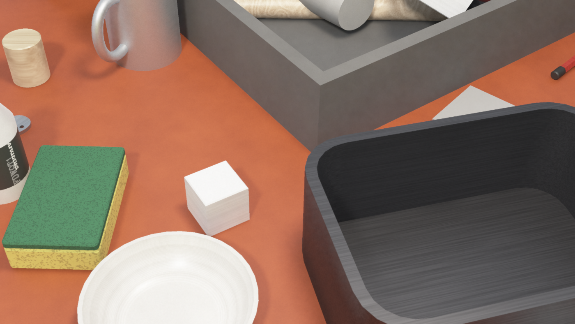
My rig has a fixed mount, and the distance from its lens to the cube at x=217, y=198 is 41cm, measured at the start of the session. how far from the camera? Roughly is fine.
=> 41cm
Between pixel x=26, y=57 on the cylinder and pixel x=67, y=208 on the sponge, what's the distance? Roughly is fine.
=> about 15cm
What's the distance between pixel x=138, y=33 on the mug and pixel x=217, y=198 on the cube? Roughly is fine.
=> about 17cm
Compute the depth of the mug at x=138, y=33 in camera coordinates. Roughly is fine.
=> about 52cm
